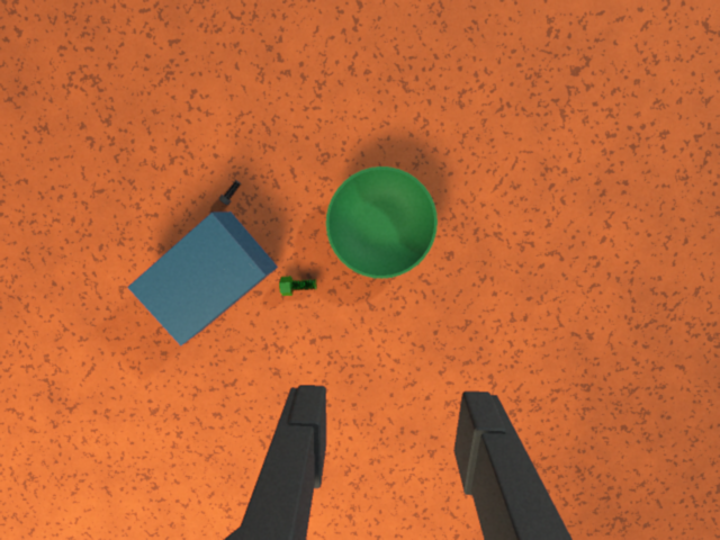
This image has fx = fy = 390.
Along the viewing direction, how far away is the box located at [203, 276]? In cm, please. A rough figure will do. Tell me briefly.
Close to 38 centimetres.
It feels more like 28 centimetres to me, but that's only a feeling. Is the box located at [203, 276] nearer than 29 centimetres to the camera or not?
No
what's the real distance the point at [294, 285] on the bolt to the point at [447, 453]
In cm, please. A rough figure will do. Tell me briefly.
26 centimetres or so.
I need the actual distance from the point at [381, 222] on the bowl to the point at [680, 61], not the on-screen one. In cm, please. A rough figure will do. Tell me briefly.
Somewhere around 33 centimetres.
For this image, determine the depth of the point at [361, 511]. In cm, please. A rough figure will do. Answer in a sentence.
It's about 47 centimetres away.
